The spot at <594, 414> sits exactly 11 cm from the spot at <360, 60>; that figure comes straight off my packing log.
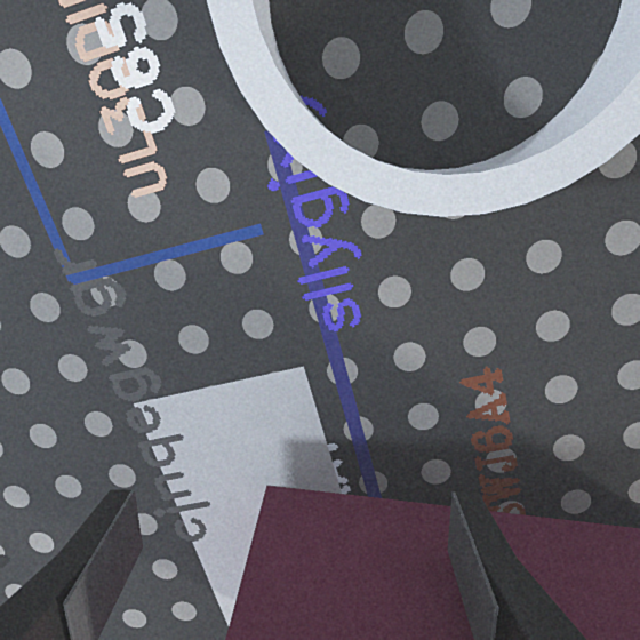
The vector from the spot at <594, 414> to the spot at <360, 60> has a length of 11 cm.
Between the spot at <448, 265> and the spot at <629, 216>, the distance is 4.3 cm.
